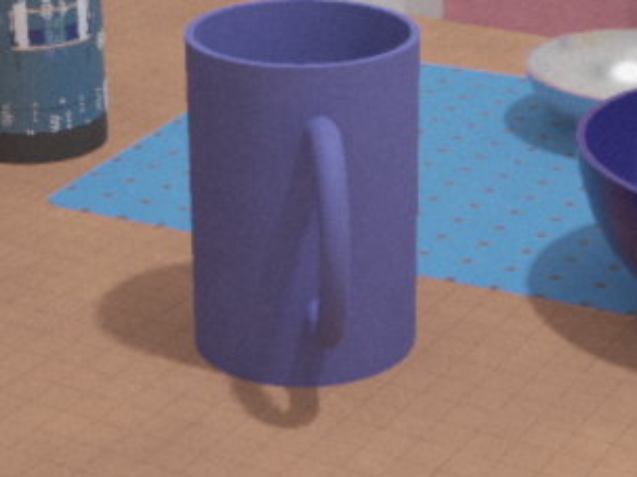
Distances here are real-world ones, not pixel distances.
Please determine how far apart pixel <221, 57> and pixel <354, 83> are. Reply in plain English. The segment joining pixel <221, 57> and pixel <354, 83> has a length of 4.3 cm.
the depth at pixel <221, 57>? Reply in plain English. Pixel <221, 57> has a depth from the camera of 58 cm.
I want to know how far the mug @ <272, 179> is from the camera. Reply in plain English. Relative to the camera, the mug @ <272, 179> sits at a depth of 58.7 cm.
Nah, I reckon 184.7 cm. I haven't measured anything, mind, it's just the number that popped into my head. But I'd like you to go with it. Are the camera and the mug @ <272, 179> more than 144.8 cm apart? No
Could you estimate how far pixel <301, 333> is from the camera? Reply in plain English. Relative to the camera, pixel <301, 333> sits at a depth of 60.8 cm.
